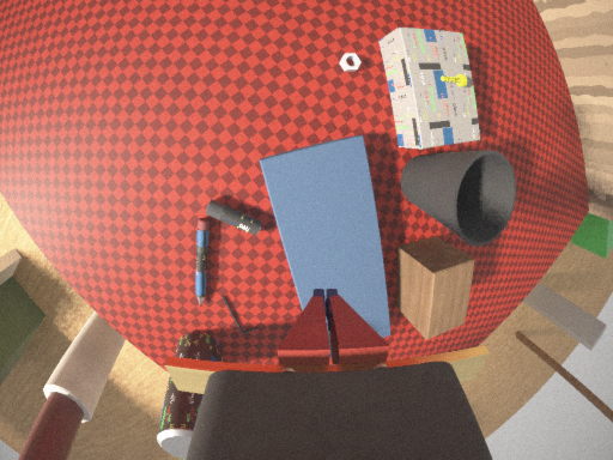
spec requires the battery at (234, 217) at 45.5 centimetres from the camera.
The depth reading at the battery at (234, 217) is 23.7 centimetres.
